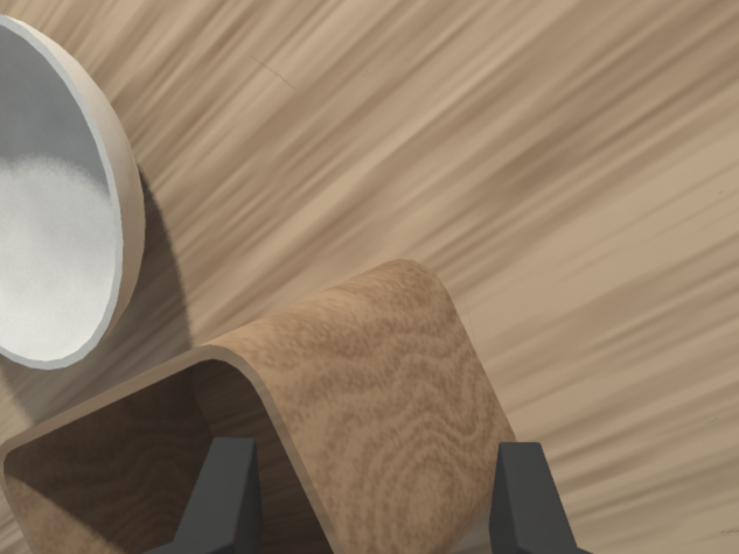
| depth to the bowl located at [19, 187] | 0.277 meters. |
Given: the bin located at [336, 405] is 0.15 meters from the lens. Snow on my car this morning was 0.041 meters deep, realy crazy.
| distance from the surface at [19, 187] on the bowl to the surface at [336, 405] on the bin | 0.18 meters. |
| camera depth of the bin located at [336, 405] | 0.15 meters. |
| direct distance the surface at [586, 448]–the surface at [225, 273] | 0.116 meters. |
